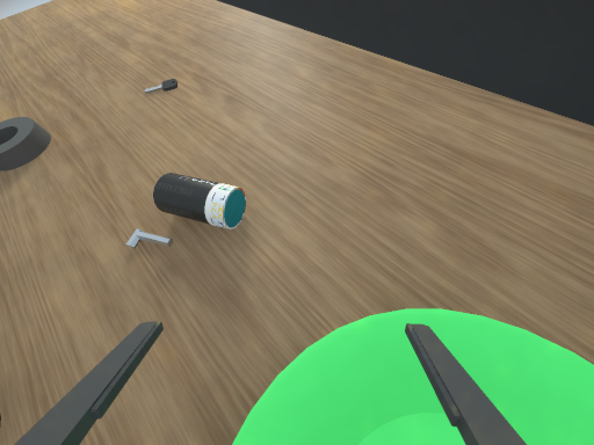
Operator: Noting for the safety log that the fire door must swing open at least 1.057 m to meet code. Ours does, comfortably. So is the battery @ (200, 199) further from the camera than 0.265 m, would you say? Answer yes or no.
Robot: No
